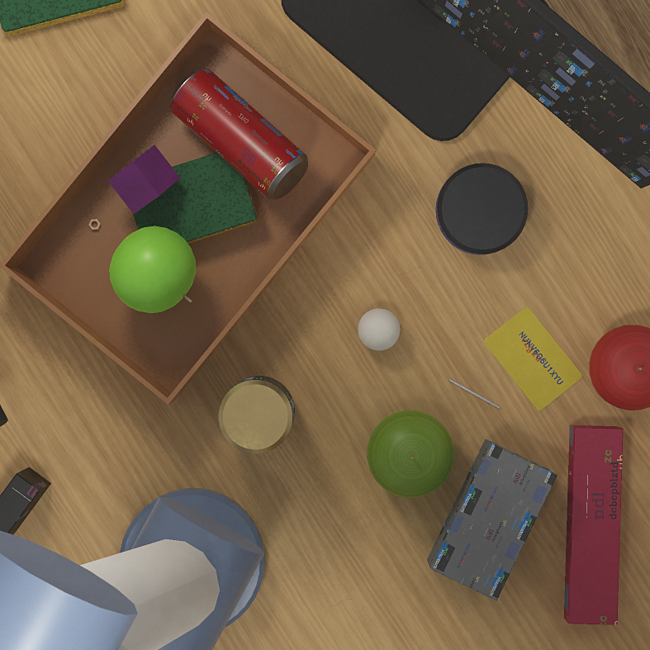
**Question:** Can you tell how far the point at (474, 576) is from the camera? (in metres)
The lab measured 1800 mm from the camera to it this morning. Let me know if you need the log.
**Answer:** 1.8 metres.

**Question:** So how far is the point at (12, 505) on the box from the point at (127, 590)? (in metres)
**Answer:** Approximately 0.49 metres.

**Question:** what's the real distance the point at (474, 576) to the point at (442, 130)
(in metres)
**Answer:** Approximately 0.42 metres.

